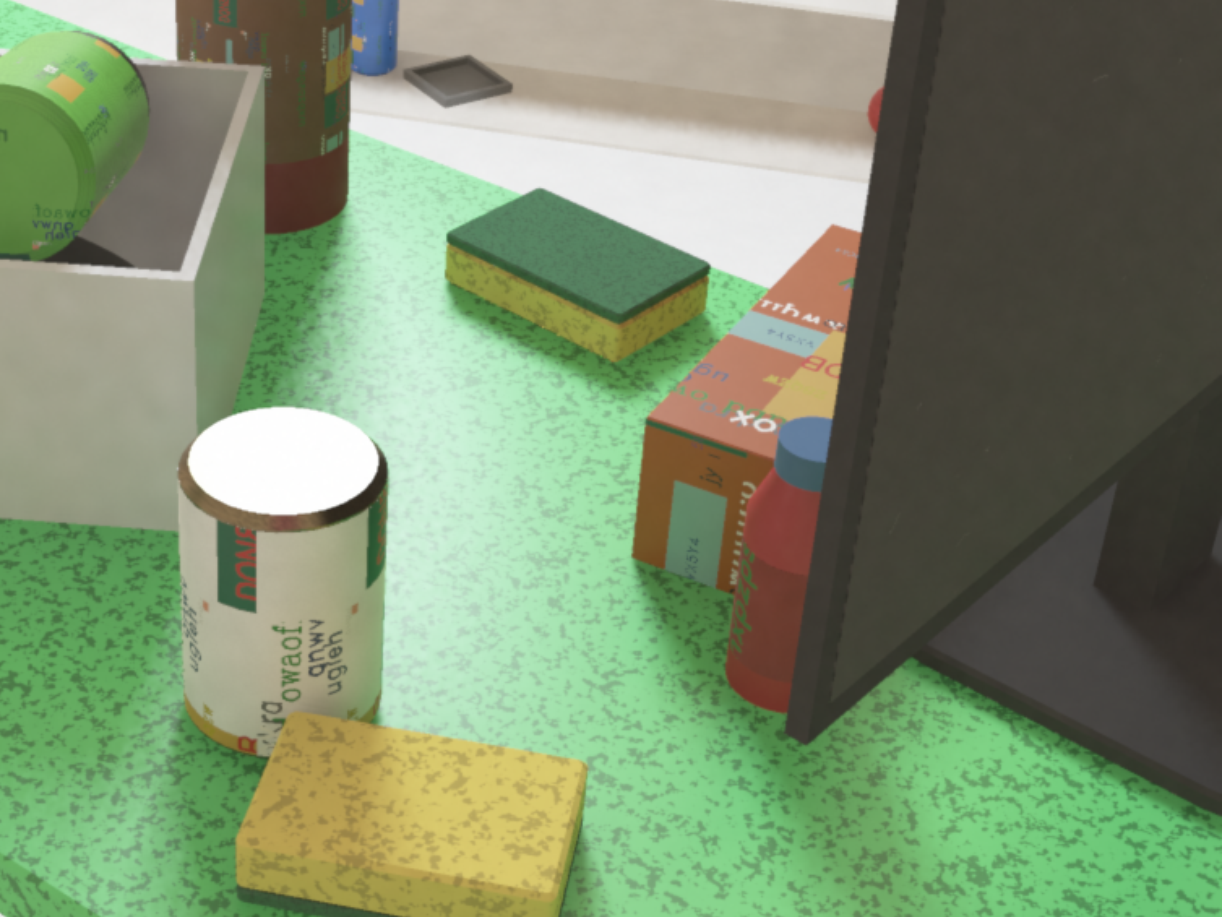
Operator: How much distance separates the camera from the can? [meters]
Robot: 0.796 metres
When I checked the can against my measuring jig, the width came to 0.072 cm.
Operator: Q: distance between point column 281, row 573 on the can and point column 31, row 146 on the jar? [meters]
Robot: 0.226 metres
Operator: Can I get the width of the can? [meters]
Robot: That 0.072 cm doesn't fit this picture. I'd estimate 0.072 metres.
